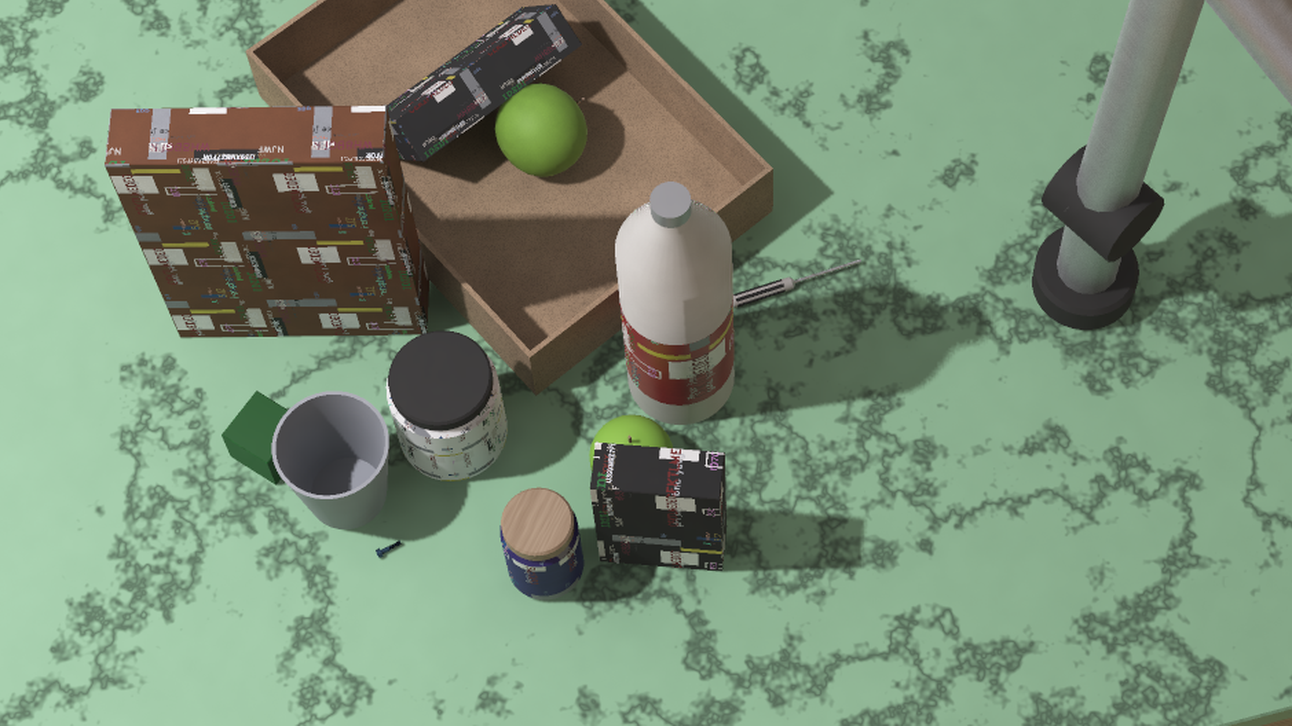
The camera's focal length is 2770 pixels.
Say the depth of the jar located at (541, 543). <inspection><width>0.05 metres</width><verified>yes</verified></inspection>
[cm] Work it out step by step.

Actual span = 5.0 cm, as given
Opposite edges: (504, 551), (578, 536)
Span in pixels = √((578 − 504)² + (551 − 536)²) = 76 px
Depth = focal length × actual span / span in pixels = 2770 × 5.0 / 76 = 182.2 cm
